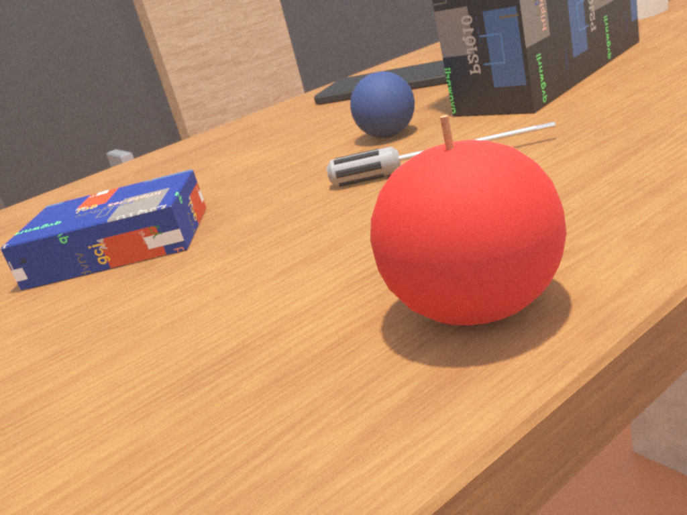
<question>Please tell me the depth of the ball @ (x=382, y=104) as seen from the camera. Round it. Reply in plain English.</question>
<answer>Roughly 43 cm from the viewpoint.</answer>
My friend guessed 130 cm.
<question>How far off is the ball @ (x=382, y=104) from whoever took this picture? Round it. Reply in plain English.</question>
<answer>I'd say 43 cm.</answer>
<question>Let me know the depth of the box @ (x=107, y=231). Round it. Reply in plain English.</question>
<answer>34 cm, roughly.</answer>
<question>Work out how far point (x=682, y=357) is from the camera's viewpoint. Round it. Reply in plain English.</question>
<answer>Roughly 21 cm from the viewpoint.</answer>
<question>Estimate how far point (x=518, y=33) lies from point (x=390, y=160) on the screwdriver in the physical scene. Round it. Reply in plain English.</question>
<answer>Somewhere around 12 cm.</answer>
